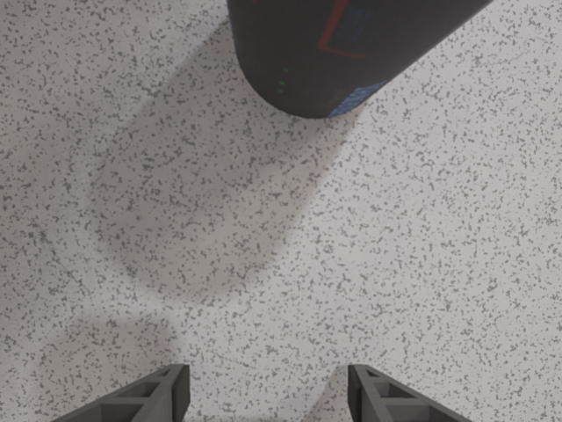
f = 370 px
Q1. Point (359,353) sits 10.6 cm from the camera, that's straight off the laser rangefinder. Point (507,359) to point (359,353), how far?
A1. About 4.4 cm.

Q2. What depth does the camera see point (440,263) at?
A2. About 10.5 cm.

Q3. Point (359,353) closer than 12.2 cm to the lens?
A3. Yep.

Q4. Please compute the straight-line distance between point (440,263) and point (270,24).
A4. About 8.3 cm.

